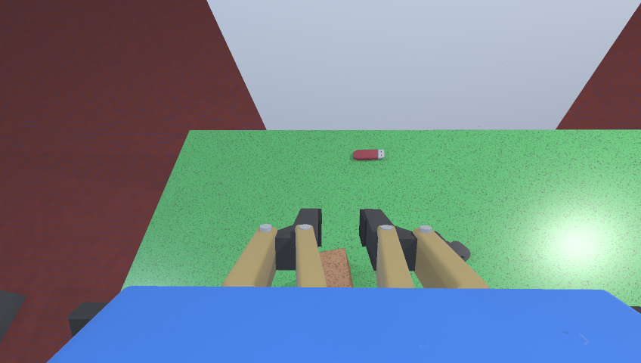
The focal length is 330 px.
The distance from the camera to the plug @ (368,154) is 48 cm.
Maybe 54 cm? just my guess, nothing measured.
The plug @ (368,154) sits 48 cm from the camera.
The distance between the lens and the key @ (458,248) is 40 cm.
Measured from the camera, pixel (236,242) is 45 cm away.
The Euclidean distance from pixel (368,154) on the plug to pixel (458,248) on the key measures 18 cm.
